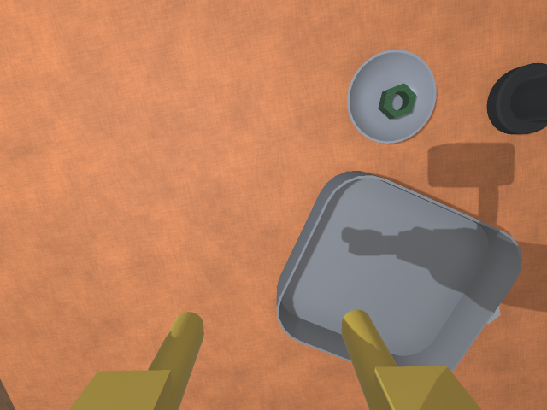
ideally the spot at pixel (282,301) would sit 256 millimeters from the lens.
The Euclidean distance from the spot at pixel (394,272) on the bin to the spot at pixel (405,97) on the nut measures 262 millimeters.
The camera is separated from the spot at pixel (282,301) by 458 millimeters.
